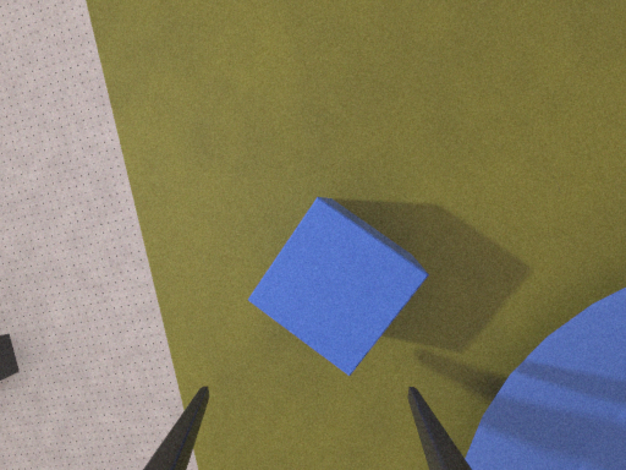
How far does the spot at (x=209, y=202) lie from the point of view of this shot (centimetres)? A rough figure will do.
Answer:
18
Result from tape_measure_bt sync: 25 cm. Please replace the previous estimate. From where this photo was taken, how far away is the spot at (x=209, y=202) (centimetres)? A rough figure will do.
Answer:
25
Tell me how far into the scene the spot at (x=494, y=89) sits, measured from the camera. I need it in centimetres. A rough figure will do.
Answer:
21
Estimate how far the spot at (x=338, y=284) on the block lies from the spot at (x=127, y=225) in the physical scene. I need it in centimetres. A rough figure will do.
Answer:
177
